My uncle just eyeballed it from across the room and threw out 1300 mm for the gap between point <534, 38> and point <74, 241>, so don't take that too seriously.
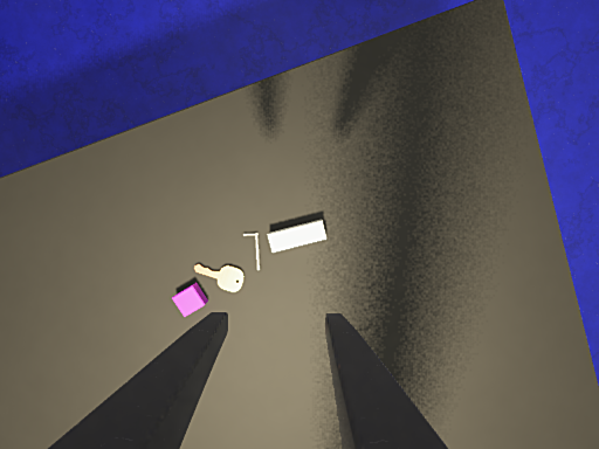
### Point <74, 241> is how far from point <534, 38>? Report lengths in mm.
roughly 1527 mm

